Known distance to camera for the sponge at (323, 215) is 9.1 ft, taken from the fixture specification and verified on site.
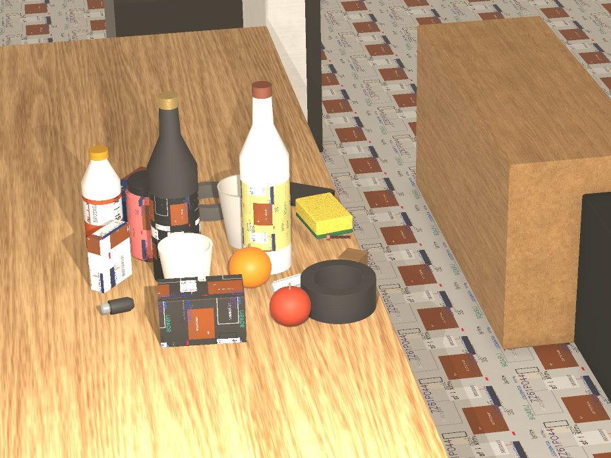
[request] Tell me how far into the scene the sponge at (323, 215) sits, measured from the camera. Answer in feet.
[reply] The camera is 9.1 ft from the sponge at (323, 215).
